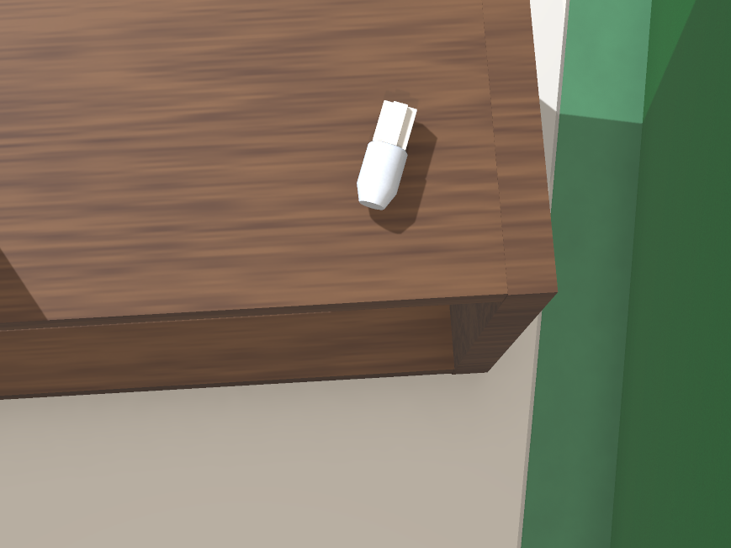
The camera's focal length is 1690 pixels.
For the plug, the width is 0.5 inches.
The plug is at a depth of 22.3 inches.
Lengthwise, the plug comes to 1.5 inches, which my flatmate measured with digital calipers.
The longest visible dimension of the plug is 1.5 inches.
